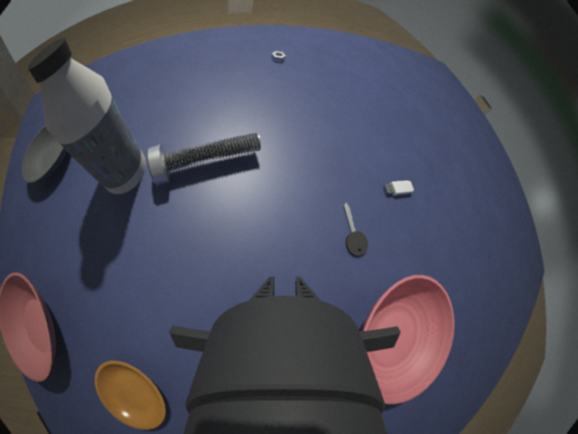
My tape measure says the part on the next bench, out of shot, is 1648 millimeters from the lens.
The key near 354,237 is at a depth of 221 millimeters.
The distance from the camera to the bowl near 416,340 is 200 millimeters.
